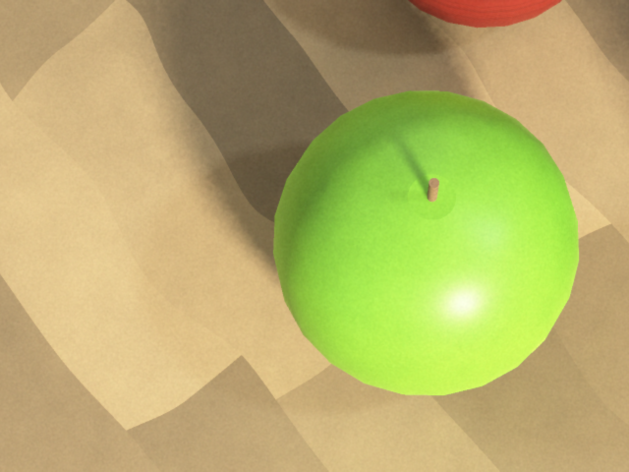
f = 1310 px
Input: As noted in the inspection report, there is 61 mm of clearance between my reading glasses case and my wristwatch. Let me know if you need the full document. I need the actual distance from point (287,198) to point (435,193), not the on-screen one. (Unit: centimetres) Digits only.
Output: 4.6
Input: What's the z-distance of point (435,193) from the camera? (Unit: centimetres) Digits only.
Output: 31.2
